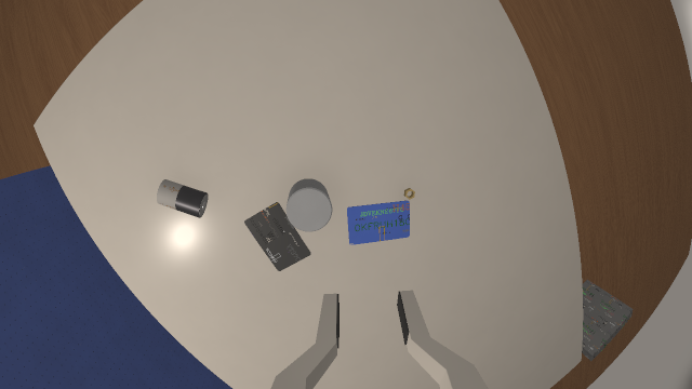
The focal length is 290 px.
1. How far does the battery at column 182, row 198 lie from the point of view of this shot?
31.1cm
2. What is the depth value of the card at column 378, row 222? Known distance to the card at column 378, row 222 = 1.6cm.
About 38.7cm, going by the photo. Is 1.6cm a typo?
